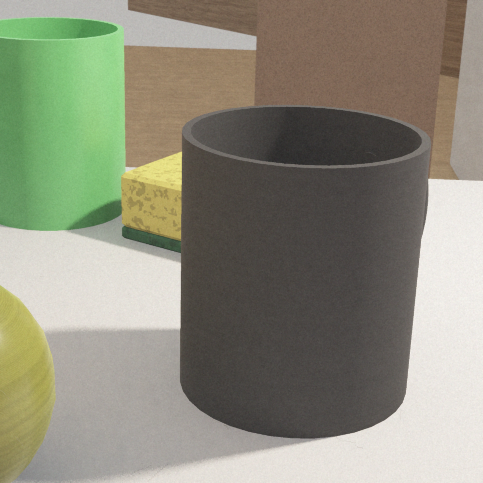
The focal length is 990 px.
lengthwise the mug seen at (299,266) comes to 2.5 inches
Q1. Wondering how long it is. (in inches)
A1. I'll go with the given 2.5 inches.

